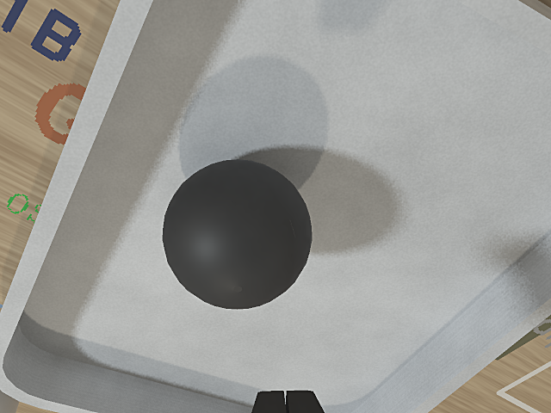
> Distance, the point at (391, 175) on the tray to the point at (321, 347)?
0.088 m
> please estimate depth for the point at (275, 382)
0.254 m
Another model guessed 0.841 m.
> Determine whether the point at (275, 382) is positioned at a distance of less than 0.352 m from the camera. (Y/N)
Y
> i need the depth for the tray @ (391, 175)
0.187 m
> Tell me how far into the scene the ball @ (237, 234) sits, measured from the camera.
0.149 m
